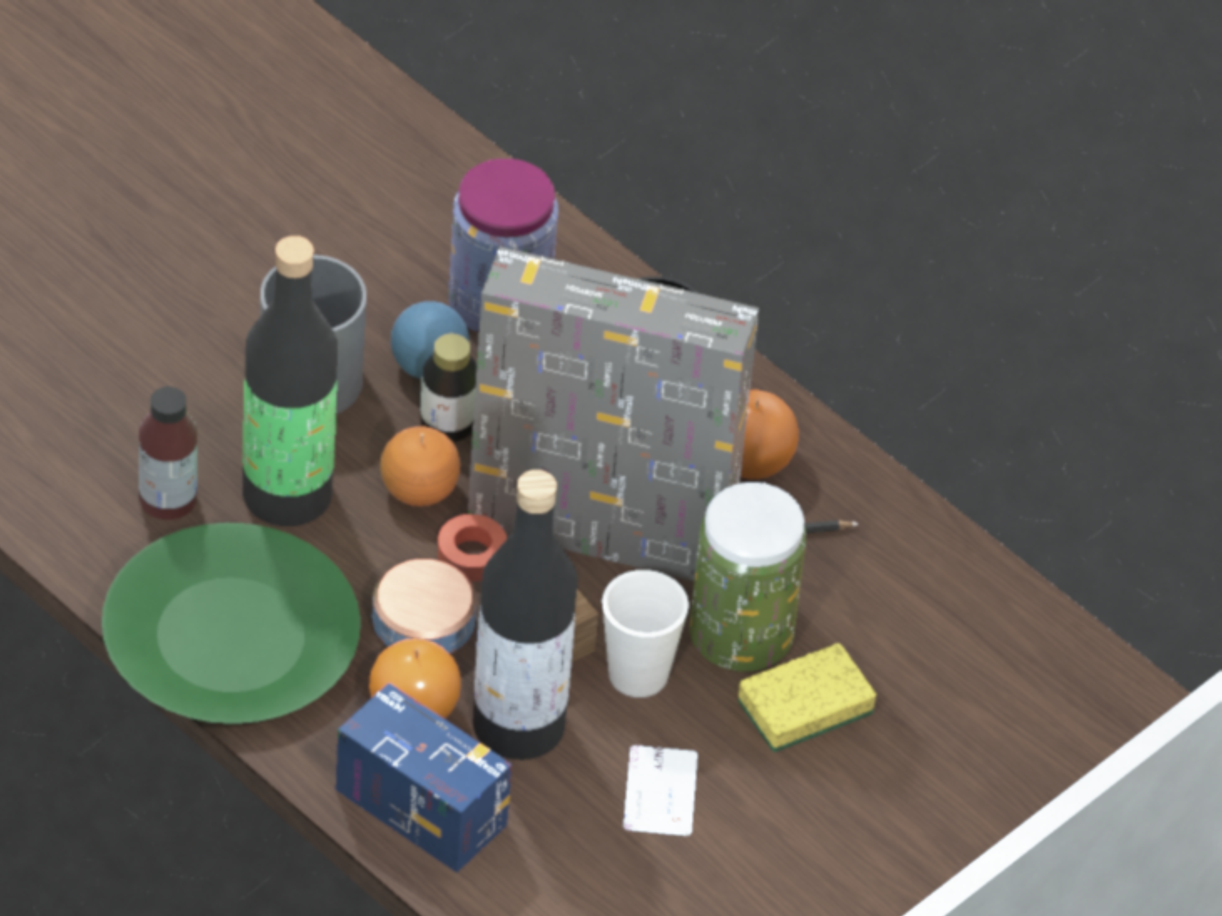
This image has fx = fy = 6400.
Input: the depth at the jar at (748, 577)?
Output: Approx. 5.18 meters.
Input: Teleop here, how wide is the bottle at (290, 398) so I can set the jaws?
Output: Approx. 0.07 meters.
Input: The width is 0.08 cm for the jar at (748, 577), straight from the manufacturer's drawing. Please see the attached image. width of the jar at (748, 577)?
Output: It looks closer to 0.08 meters, so I'd double-check that 0.08 cm.
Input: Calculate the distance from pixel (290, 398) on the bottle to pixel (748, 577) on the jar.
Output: Approx. 0.4 meters.
